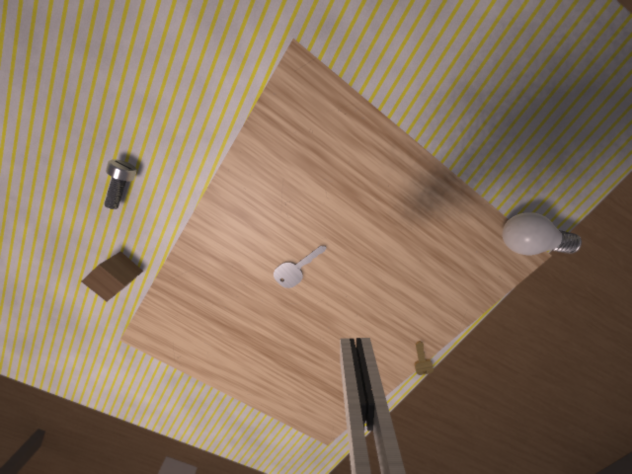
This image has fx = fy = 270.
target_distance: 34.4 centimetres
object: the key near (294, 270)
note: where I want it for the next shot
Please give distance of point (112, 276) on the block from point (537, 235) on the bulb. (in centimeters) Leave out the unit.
33.8
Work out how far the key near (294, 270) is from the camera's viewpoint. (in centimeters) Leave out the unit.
25.1
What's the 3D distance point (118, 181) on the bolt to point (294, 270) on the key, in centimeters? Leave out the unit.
15.9
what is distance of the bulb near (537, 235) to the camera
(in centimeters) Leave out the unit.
20.1
